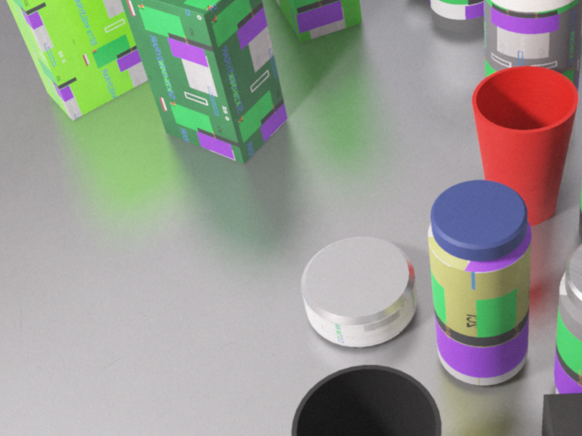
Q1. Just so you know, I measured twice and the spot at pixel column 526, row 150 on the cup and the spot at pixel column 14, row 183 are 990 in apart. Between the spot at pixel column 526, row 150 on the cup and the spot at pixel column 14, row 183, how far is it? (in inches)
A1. That 990 in doesn't fit this picture. I'd estimate 18.8 in.

